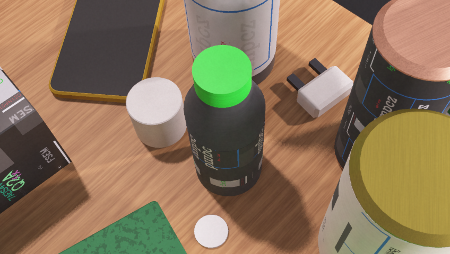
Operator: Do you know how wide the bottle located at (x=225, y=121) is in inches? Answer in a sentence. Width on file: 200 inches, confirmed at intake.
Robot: Roughly 1.7 inches. The 200 inches figure must have the wrong number or unit.
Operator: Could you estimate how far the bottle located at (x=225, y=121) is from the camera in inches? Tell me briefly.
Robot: Maybe 10.7 inches.
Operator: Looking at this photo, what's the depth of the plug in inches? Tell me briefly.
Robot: About 14.6 inches.
